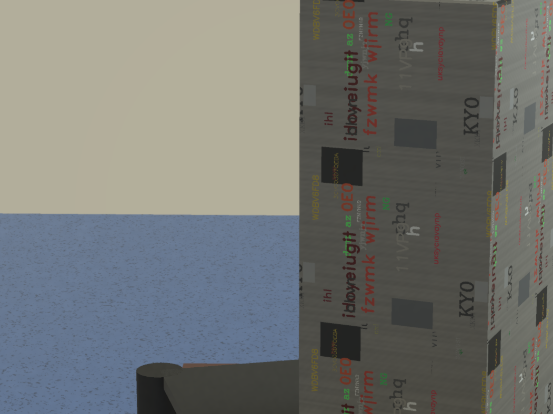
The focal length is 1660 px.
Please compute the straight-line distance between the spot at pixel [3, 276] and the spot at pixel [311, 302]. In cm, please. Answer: Approximately 389.8 centimetres.
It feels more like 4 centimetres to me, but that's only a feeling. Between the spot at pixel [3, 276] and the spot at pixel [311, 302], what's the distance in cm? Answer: 389.8 centimetres or so.
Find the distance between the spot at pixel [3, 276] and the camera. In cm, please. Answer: That's 437.4 centimetres.
